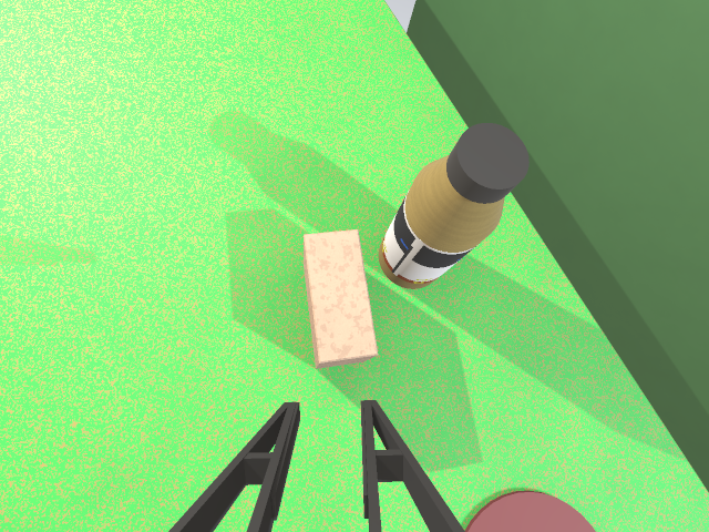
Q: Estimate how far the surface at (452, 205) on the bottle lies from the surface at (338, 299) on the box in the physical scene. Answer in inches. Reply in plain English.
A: About 3 in, straight-line.
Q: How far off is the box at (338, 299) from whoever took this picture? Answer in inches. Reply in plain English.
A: 8.7 in or so.
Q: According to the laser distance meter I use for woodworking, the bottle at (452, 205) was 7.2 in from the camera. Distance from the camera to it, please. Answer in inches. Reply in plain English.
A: Depth: 7.2 in.
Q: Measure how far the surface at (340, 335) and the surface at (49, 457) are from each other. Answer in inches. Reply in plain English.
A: I get 7 in.
